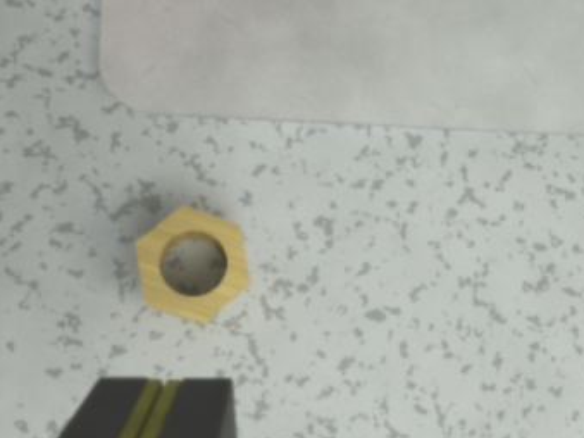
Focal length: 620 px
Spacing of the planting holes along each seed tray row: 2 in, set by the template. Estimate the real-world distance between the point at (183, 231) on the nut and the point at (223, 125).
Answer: 1.5 in.
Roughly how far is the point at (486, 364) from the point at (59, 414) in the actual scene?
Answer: 4.5 in.
